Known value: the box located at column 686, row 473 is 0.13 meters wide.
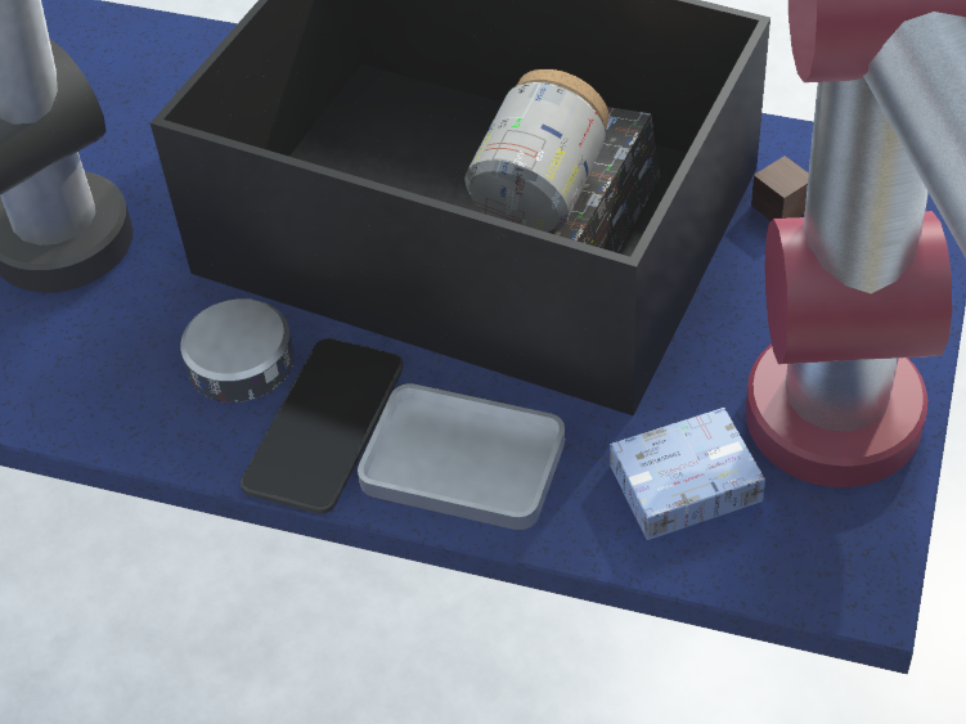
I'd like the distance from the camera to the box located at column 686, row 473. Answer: 1.59 meters.
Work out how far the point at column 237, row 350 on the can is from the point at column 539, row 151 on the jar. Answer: It comes to 0.38 meters.
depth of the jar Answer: 1.65 meters from the camera.
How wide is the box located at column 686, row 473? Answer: From what you told me, 0.13 meters.
